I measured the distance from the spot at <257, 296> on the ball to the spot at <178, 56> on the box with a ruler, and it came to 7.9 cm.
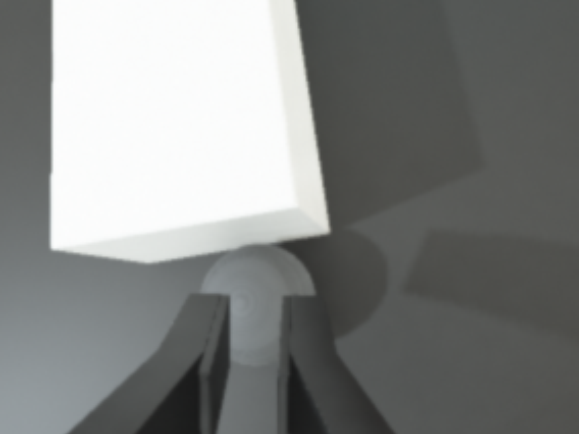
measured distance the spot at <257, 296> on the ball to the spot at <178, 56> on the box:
7.9 cm.
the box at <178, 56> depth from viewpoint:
16.4 cm.
